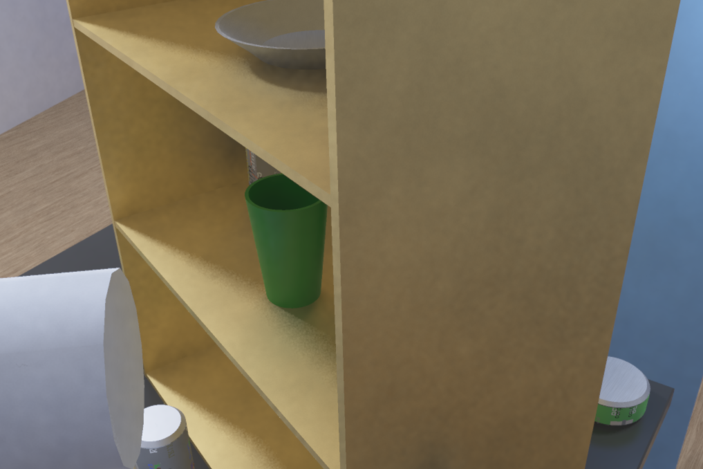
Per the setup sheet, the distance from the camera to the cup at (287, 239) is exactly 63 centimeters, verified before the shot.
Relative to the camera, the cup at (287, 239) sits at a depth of 63 centimeters.
